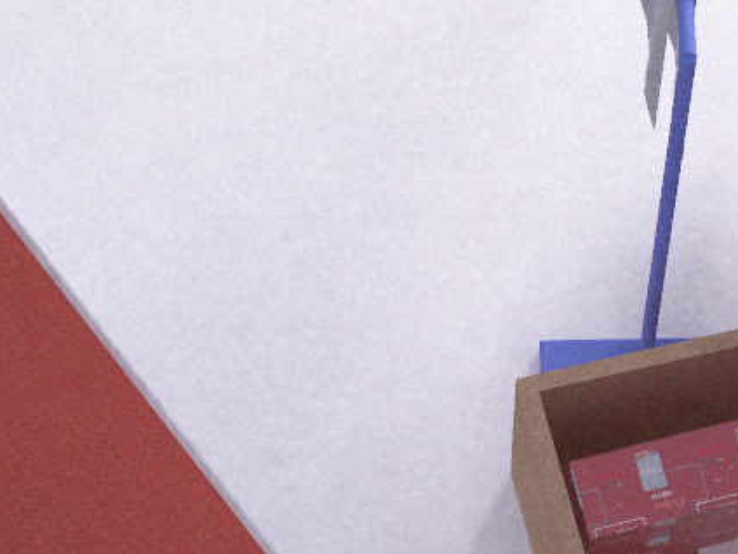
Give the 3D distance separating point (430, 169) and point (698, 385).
Close to 0.33 metres.
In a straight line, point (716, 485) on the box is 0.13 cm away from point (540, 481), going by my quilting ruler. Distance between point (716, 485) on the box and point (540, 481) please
I think there's been a mix-up: it looks like 0.13 metres, not 0.13 cm.
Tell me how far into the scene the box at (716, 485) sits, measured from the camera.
Its depth is about 2.23 metres.
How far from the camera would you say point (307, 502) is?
I'd estimate 2.43 metres.
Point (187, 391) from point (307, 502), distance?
Around 0.13 metres.
